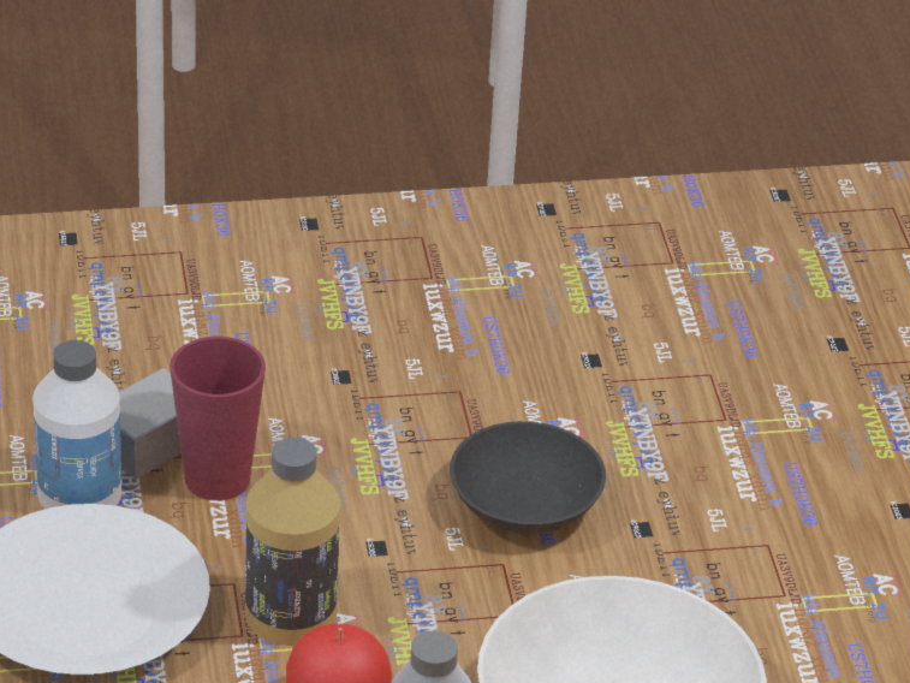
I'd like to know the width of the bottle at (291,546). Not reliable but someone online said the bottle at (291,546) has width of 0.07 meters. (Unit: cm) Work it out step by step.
Distance ≈ 224.8 cm
Edges: (245, 541), (338, 541)
Size in the image = 338 - 245 = 93 px
Focal length ≈ 3330 px
True size = distance · size in the image / focal length = 224.8 · 93 / 3330 = 6.3 cm
